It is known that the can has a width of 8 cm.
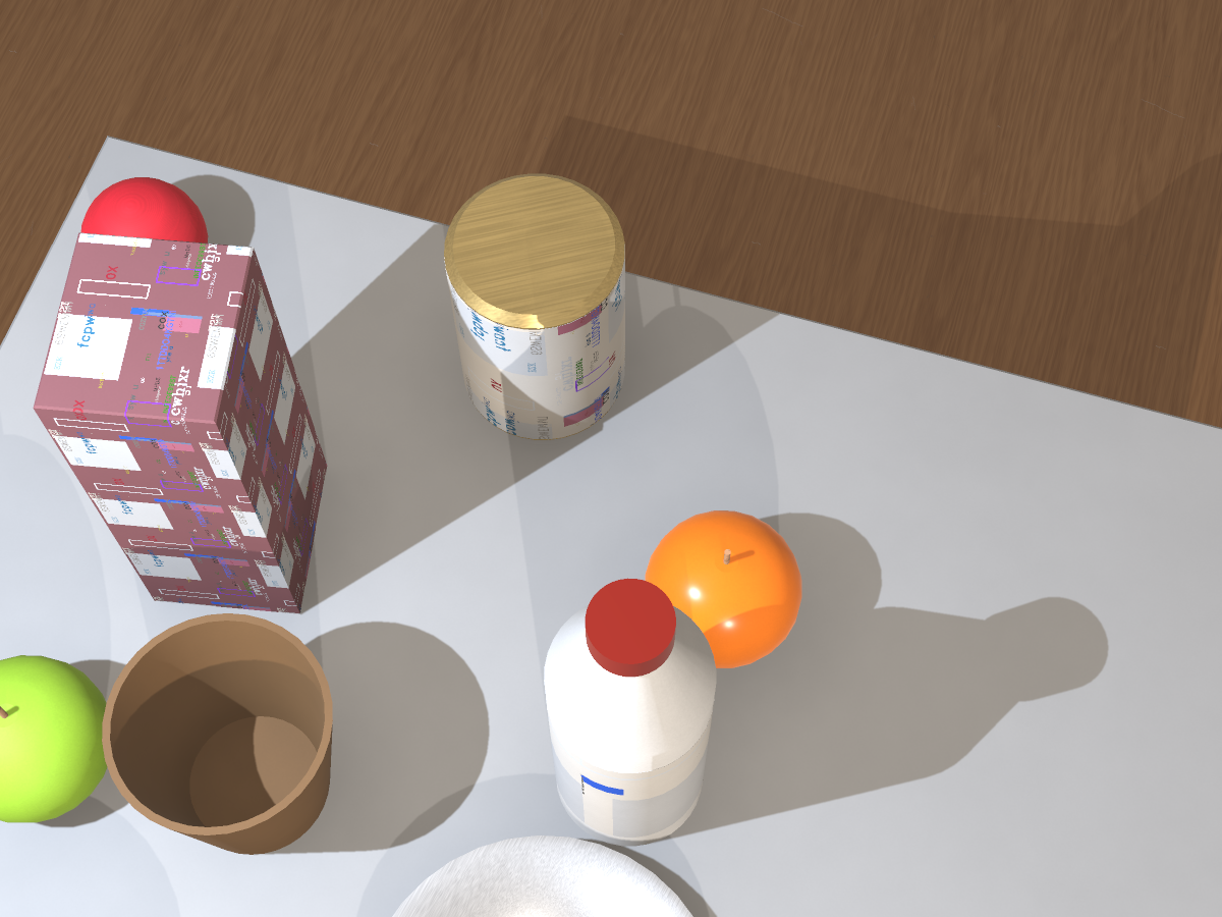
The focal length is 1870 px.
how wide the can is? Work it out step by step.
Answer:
Real span ~ 8.0 cm (as stated)
No estimate is needed, so the answer is 8.0 cm.
